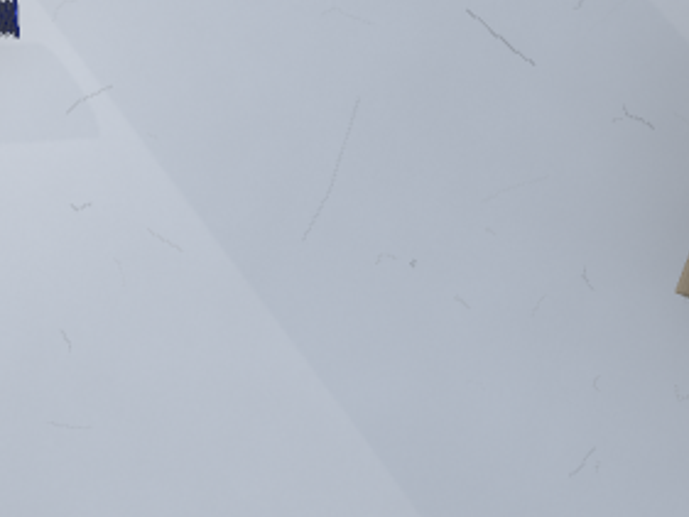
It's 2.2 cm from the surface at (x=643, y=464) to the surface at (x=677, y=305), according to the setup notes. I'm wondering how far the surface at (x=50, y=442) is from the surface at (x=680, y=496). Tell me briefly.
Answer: I get 8.5 cm.
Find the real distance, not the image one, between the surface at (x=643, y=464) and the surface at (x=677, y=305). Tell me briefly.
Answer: I get 2.2 cm.
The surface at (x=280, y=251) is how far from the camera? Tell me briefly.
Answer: The camera is 16.2 cm from the surface at (x=280, y=251).
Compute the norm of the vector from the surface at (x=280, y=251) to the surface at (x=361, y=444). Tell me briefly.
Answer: It comes to 2.8 cm.
